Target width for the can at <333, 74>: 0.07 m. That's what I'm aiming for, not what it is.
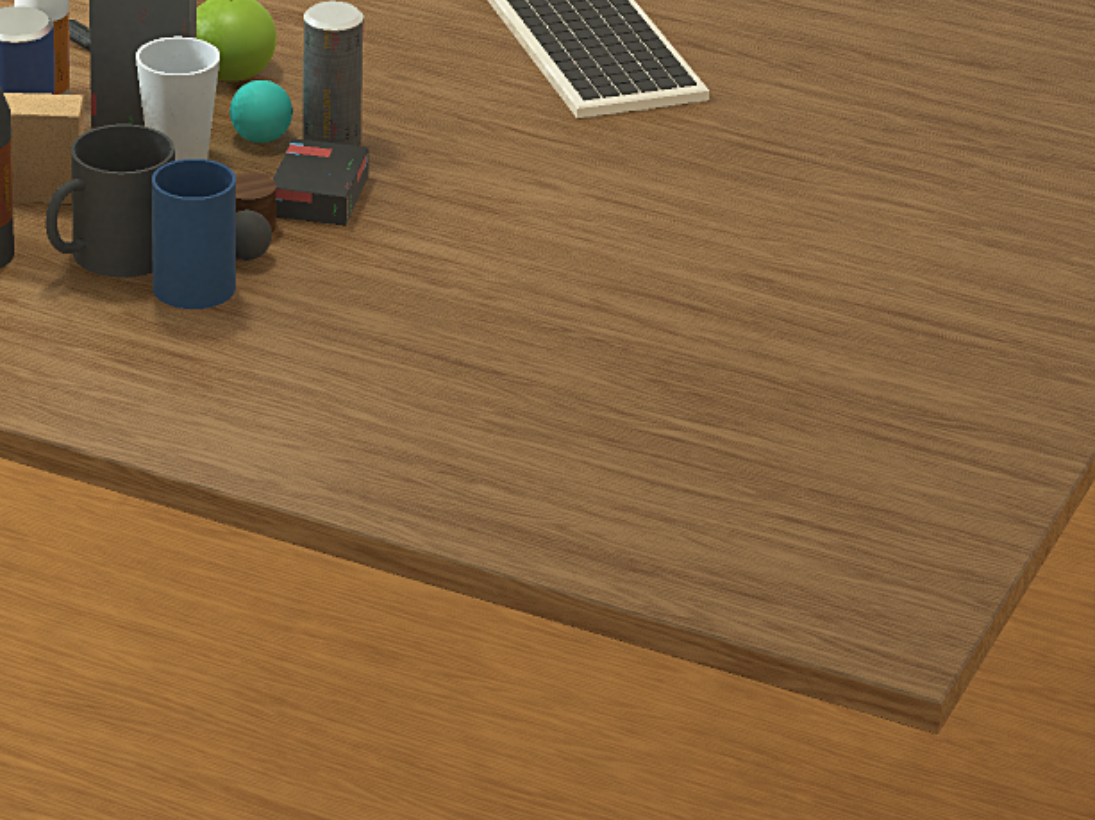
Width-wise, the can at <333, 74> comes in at 0.05 m.
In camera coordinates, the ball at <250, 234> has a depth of 3.49 m.
